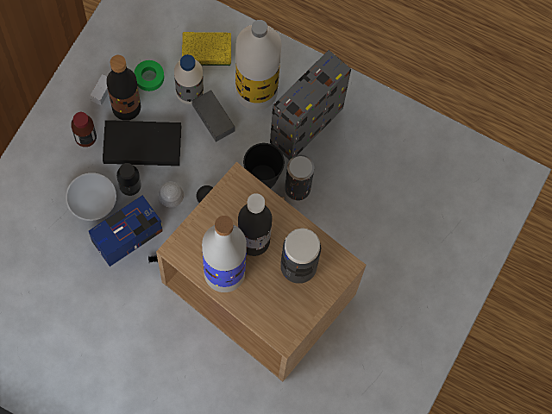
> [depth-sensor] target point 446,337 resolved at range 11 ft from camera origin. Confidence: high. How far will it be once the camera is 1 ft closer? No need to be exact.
10 ft
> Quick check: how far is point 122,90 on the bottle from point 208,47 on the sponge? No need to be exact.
1 ft
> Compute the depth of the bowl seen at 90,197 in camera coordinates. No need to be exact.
11 ft
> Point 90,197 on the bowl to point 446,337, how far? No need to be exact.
3 ft
